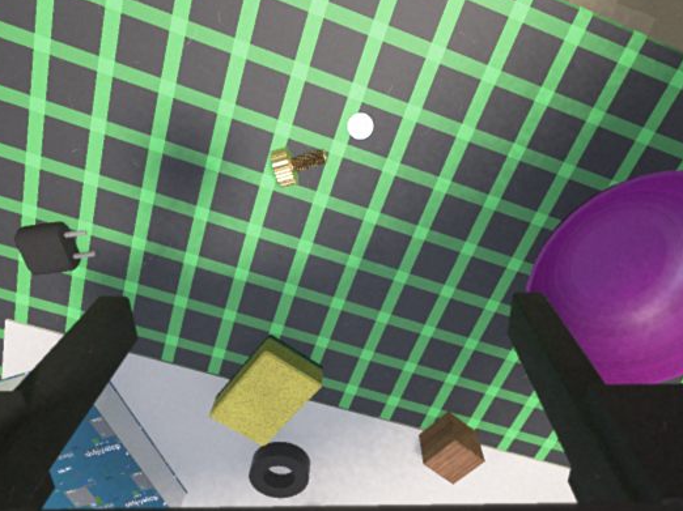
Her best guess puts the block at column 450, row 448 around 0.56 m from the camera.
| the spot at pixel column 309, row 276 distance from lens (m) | 0.46 |
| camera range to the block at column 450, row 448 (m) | 0.48 |
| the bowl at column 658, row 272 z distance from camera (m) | 0.44 |
